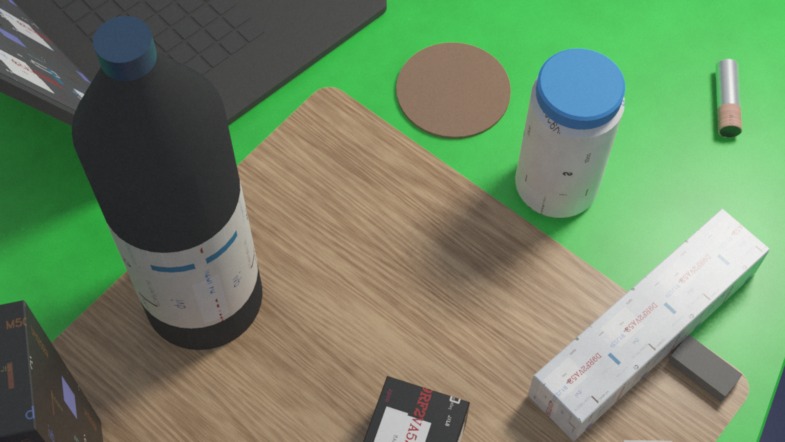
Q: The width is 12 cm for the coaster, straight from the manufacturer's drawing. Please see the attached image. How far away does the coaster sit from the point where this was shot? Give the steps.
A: True size = 12.0 cm (from the question)
Edge pixels: (396, 90), (510, 90)
Size in pixels = 510 − 396 = 114 px
Focal length ≈ 1190 px
Distance from the camera = focal length × true size / size in pixels = 1190 × 12.0 / 114 = 125.3 cm
